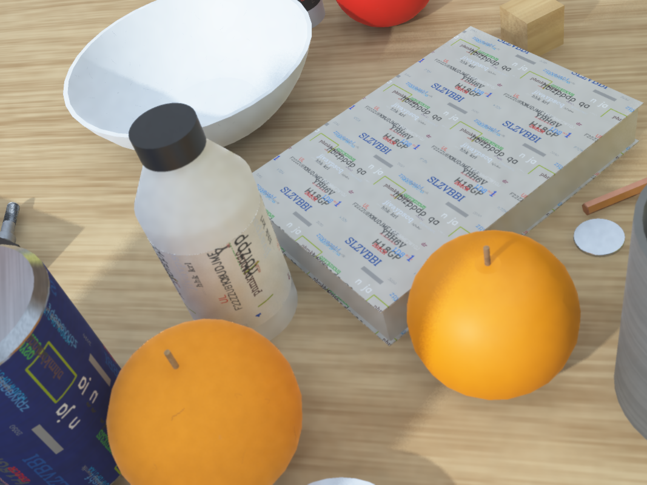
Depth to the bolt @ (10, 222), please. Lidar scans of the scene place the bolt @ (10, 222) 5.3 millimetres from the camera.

About 497 millimetres, going by the photo. Is 5.3 millimetres a typo?

